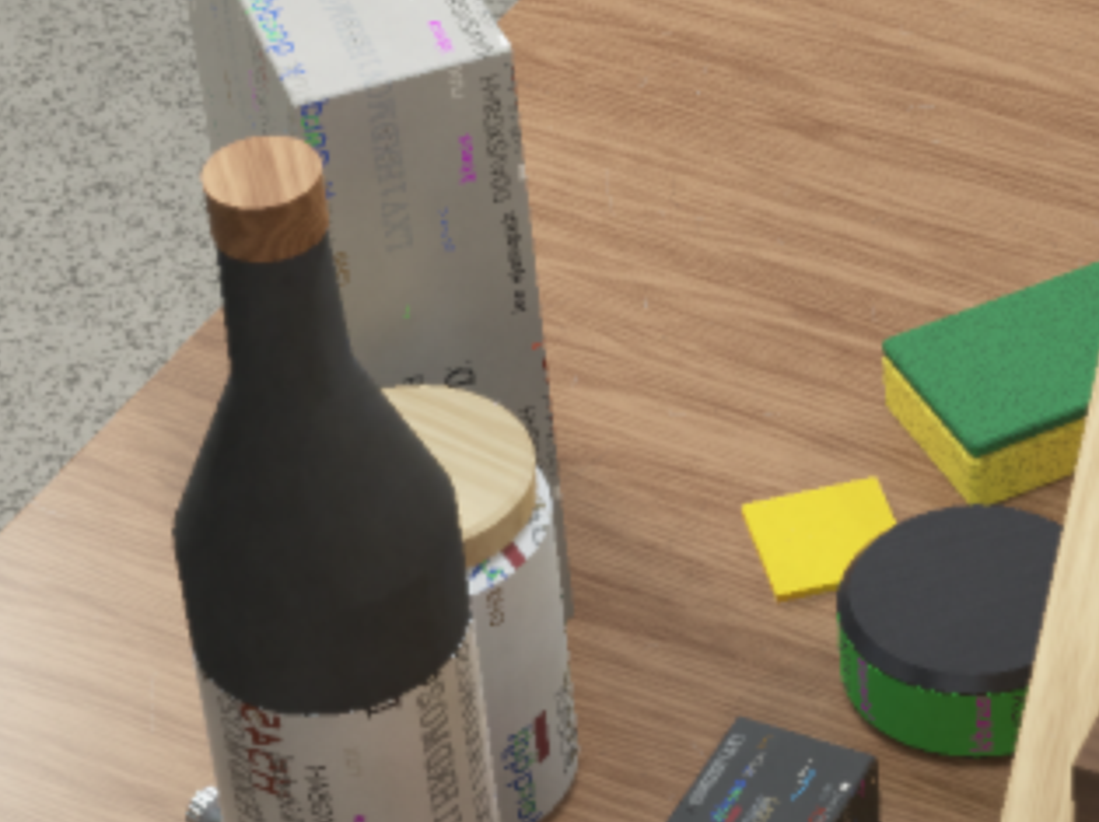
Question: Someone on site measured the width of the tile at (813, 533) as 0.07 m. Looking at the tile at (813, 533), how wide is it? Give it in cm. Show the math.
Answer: Real size = 7.0 cm, as given
No estimate is needed, so the answer is 7.0 cm.
